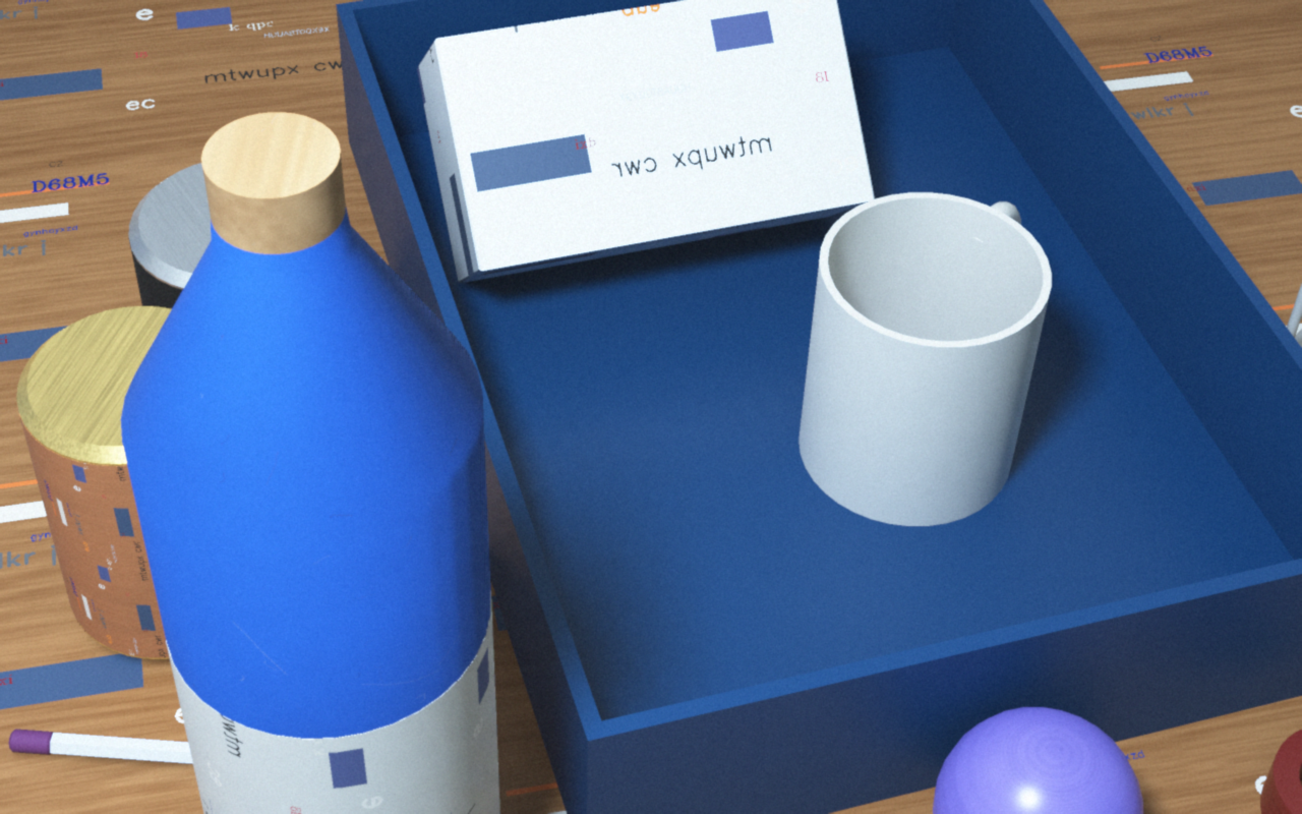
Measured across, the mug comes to 0.081m.
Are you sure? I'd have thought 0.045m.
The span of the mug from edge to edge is 0.081m.
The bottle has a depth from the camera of 0.479m.
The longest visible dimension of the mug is 0.126m.
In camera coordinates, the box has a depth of 0.84m.
